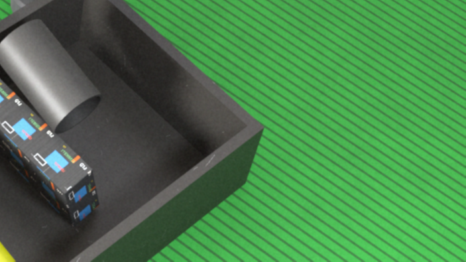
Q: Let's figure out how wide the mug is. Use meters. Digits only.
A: 0.07
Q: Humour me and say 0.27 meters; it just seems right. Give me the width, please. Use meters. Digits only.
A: 0.07
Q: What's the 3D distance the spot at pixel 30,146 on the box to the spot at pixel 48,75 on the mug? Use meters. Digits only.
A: 0.08
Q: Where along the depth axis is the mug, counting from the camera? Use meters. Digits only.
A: 1.33
